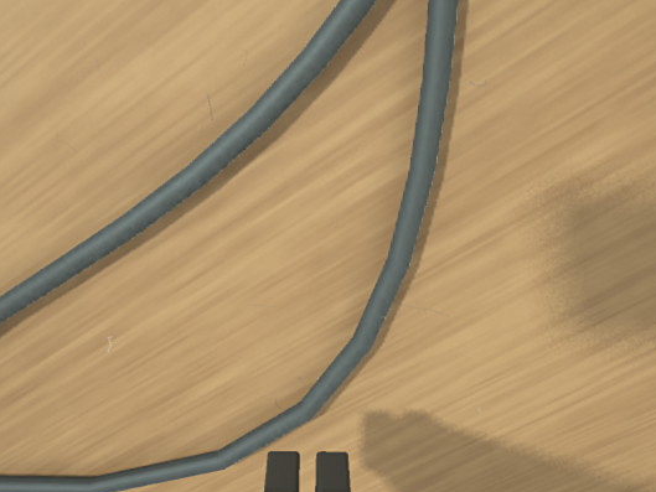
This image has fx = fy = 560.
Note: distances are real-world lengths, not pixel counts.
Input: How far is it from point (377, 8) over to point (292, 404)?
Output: The distance is about 96 mm.
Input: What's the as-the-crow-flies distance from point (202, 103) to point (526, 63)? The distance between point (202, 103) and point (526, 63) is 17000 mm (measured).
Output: It looks closer to 63 mm, so I'd double-check that 17000 mm.
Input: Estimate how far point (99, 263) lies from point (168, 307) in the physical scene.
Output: I get 18 mm.
